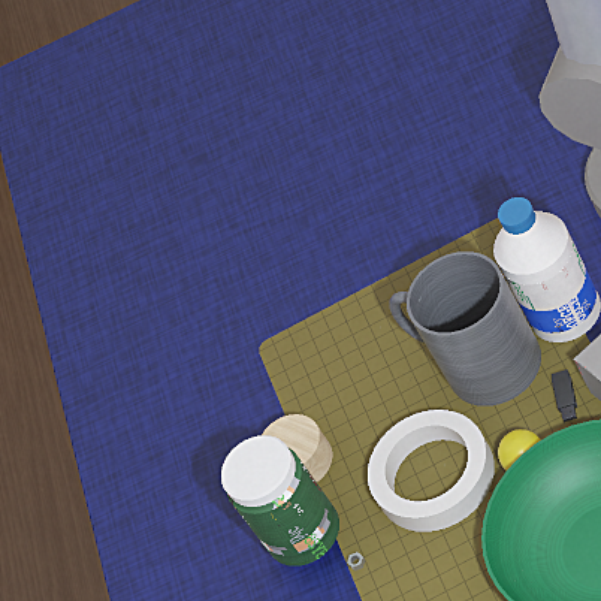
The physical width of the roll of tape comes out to 0.11 metres.
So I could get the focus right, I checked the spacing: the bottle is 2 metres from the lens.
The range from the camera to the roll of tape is 1.99 metres.
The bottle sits 2 metres from the camera.
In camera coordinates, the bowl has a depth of 1.95 metres.
